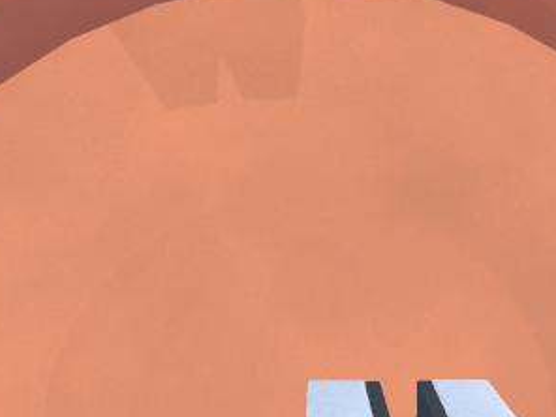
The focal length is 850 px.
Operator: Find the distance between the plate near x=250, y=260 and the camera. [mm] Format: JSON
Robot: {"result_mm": 199}
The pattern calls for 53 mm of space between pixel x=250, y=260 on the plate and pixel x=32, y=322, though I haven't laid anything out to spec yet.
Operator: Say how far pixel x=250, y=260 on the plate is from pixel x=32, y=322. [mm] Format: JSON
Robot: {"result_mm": 52}
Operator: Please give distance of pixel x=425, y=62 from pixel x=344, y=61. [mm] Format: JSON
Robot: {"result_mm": 17}
